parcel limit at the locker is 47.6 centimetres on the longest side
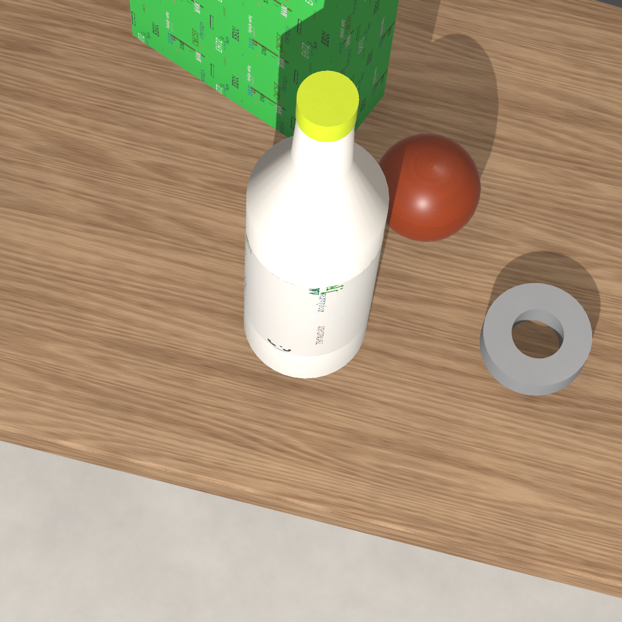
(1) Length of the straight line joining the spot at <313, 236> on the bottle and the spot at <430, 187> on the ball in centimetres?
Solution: ~18.3 centimetres.
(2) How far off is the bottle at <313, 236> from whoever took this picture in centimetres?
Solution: ~106.4 centimetres.
